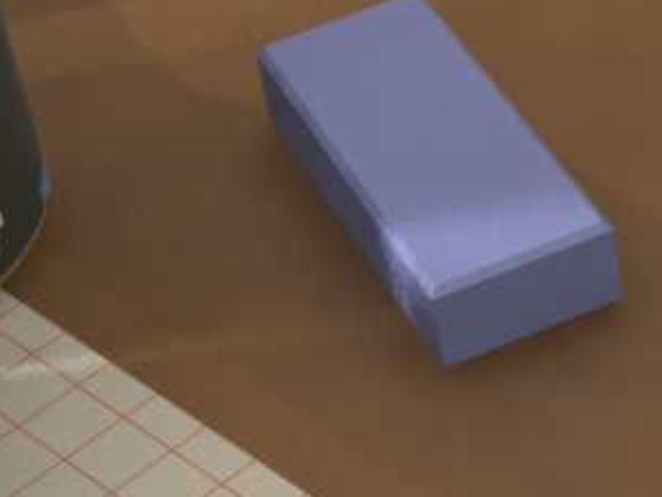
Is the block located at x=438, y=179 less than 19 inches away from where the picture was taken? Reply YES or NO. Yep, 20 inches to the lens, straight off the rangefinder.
NO
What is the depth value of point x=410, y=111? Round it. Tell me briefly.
The camera is 21 inches from point x=410, y=111.
